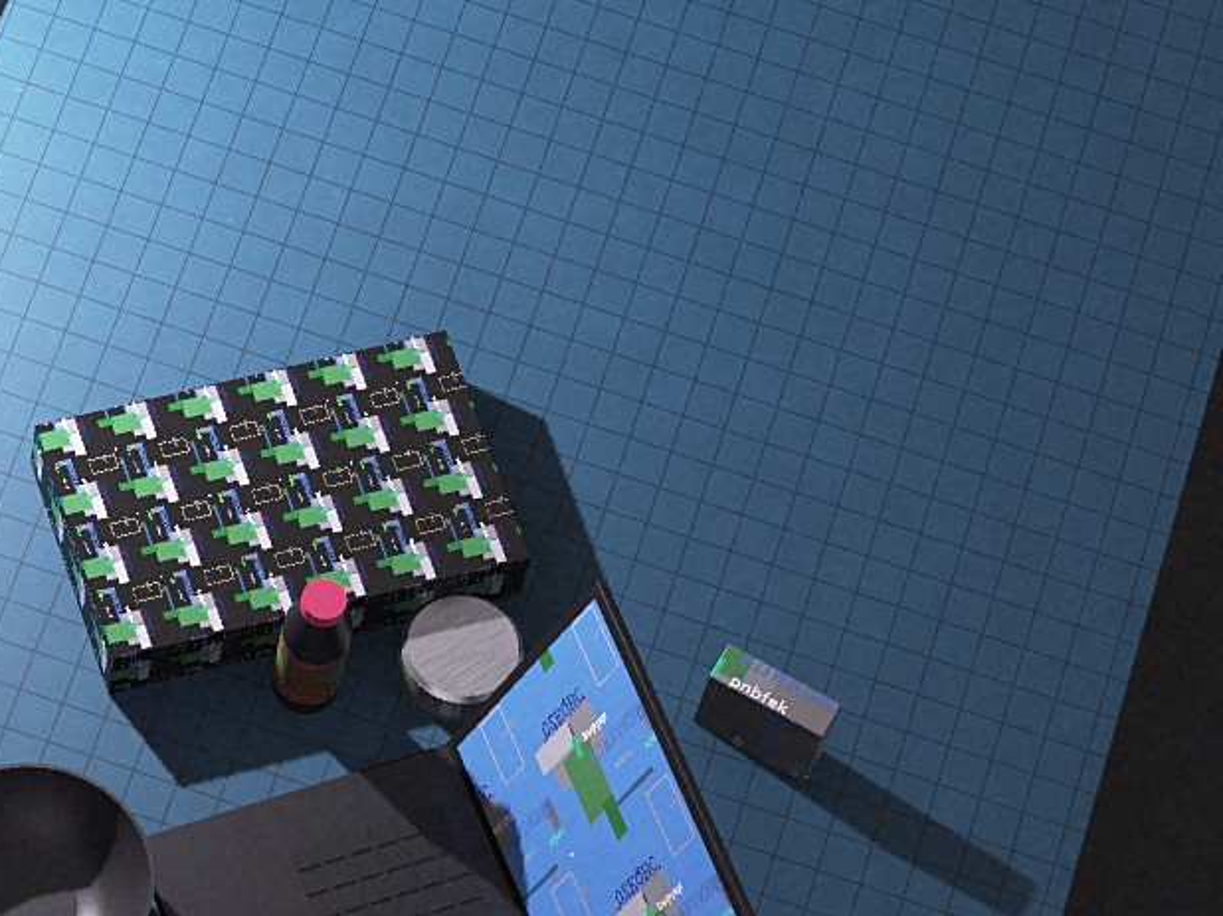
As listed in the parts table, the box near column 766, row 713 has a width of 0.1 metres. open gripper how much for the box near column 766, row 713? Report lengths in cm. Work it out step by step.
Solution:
Physical size ≈ 10.0 cm (from the question)
No estimate is needed, so the answer is 10.0 cm.
